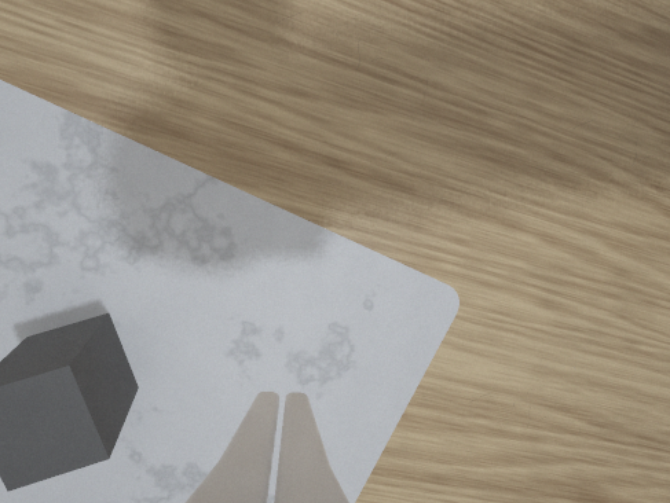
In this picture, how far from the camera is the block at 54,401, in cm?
20.7 centimeters
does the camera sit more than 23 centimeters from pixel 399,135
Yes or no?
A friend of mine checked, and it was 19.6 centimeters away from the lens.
no
